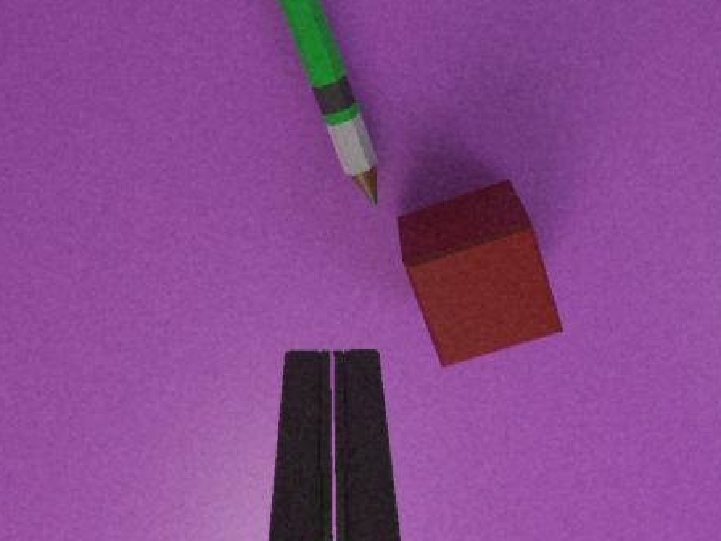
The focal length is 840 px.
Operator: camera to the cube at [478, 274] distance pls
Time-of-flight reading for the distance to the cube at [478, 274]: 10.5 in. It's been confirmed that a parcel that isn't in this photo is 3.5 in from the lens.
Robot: 10.5 in
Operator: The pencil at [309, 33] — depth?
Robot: 10.3 in
